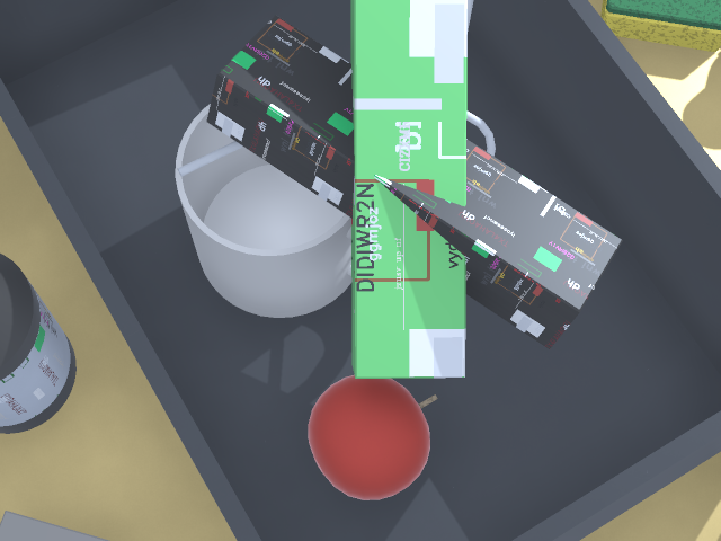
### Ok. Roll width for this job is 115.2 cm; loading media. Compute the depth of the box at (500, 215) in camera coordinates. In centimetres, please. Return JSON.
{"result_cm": 53.6}

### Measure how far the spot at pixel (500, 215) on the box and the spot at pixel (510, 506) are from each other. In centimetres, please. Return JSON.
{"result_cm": 15.8}

